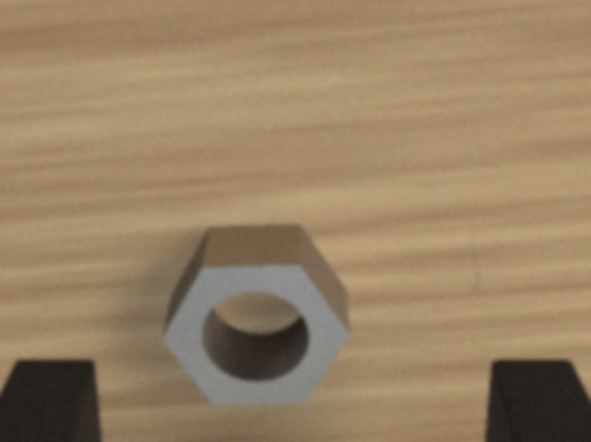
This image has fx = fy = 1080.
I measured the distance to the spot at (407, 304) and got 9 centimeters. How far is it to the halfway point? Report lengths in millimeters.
45 millimeters
